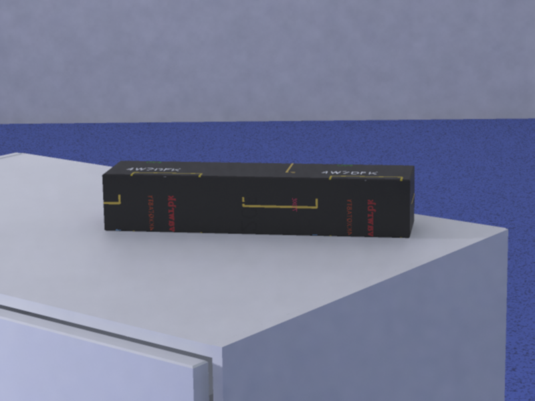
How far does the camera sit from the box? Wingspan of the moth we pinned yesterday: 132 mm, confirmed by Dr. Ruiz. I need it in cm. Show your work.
Real size ≈ 20.7 cm
Edges: (103, 196), (414, 201)
Size in the image = √((414 - 103)² + (201 - 196)²) = 311 px
Focal length ≈ 1450 px
Depth = focal length × real size / size in the image = 1450 × 20.7 / 311 = 96.5 cm
